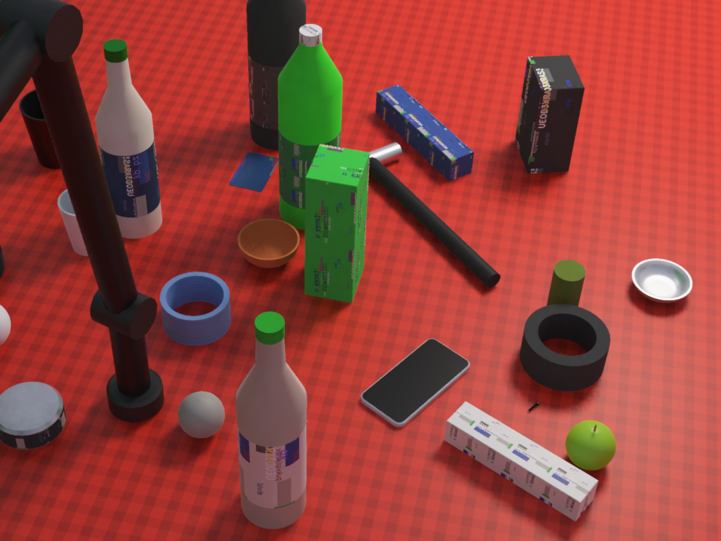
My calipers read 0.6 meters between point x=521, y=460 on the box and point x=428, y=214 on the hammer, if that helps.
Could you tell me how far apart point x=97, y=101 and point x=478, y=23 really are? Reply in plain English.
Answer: I get 0.9 meters.
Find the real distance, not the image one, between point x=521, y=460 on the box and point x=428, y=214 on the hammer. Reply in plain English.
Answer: 0.6 meters, as you mentioned.
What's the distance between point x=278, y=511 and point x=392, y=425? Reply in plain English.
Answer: It comes to 0.27 meters.
